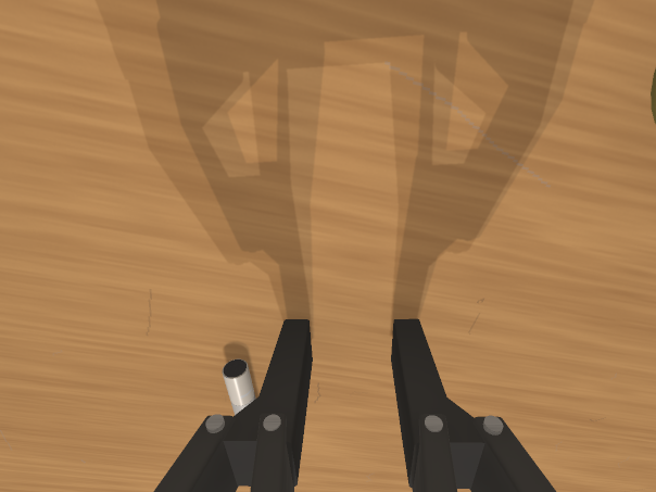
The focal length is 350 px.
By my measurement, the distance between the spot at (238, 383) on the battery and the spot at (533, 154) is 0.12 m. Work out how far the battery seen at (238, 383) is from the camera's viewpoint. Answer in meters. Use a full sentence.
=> Along the camera's viewing axis, the battery seen at (238, 383) is 0.127 m out.
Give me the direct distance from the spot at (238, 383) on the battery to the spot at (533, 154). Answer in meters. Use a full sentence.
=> As the crow flies, the spot at (238, 383) on the battery to the spot at (533, 154) is 0.12 m.
